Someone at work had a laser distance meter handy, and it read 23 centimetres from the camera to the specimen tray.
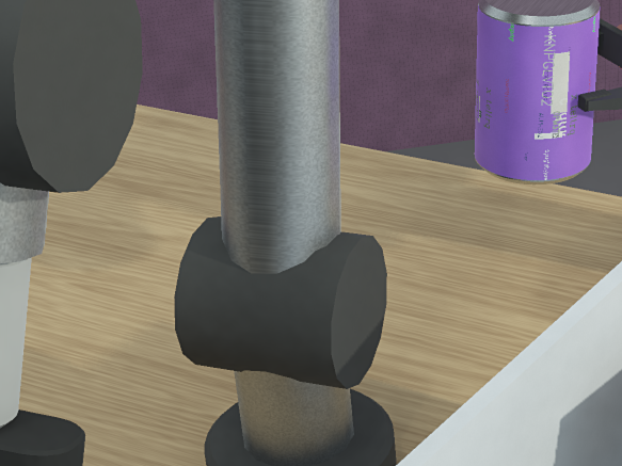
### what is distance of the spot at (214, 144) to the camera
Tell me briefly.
149.9 centimetres from the camera.

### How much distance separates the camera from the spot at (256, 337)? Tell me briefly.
97.4 centimetres.

